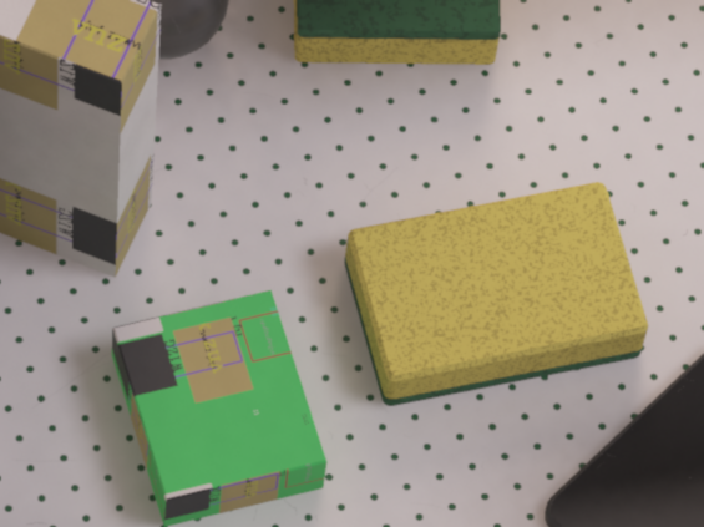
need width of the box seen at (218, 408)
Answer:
0.07 metres
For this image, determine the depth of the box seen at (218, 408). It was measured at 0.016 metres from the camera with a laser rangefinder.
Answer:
About 1.81 metres, going by the photo. Is 0.016 metres a typo?
